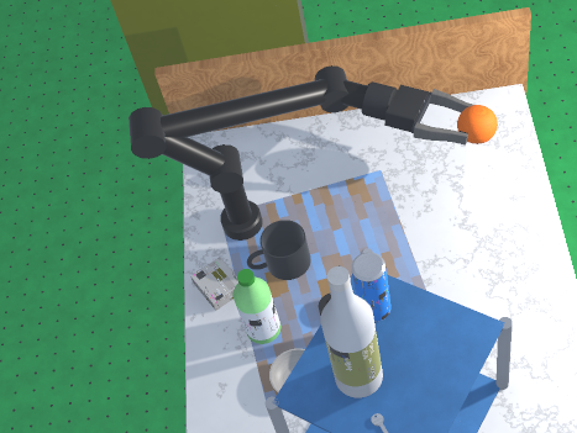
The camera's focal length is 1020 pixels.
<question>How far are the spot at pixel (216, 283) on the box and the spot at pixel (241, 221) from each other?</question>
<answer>0.14 meters</answer>
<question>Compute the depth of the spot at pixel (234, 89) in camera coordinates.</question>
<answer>2.15 meters</answer>
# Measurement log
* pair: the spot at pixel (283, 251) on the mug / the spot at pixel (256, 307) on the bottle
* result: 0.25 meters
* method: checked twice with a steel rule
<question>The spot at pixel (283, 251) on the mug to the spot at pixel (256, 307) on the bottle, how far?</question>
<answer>0.25 meters</answer>
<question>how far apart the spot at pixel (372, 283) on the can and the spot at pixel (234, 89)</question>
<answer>0.76 meters</answer>
